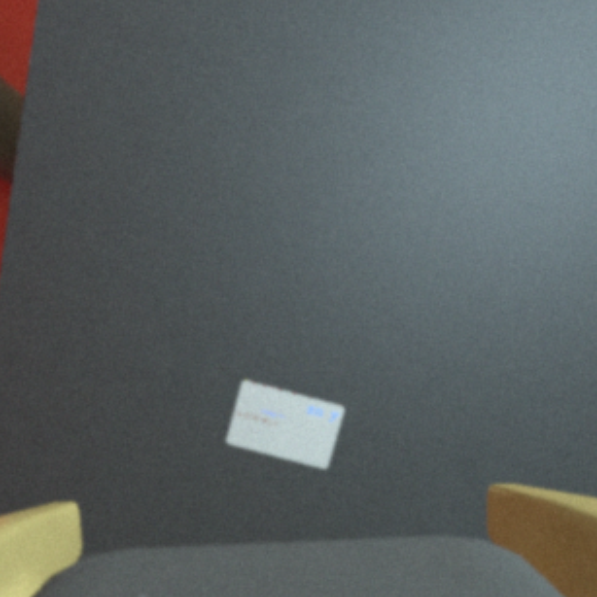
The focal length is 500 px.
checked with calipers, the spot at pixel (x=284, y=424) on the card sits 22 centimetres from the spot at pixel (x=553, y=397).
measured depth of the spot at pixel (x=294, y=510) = 39.1 centimetres
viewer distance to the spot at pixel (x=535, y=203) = 41.1 centimetres
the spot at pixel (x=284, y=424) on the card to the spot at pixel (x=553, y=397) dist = 22 centimetres
